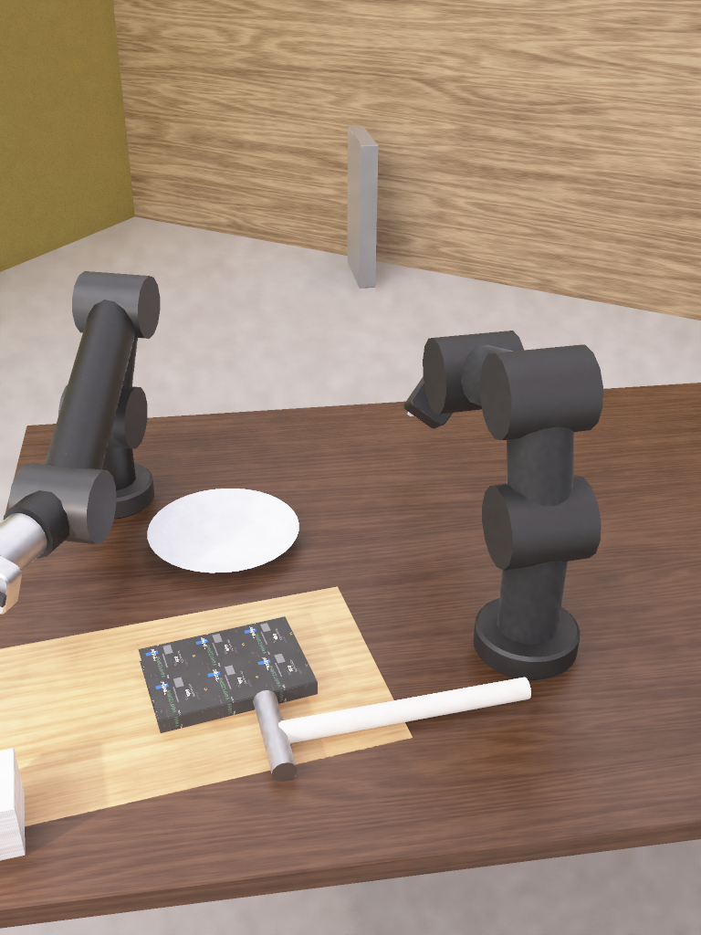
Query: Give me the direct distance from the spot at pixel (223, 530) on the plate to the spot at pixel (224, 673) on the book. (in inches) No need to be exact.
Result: ~12 inches.
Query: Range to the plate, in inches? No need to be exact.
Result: ~57 inches.
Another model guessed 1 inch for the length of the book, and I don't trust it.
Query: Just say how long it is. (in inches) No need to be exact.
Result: ~7 inches.
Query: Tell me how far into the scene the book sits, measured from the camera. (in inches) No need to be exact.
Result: ~46 inches.
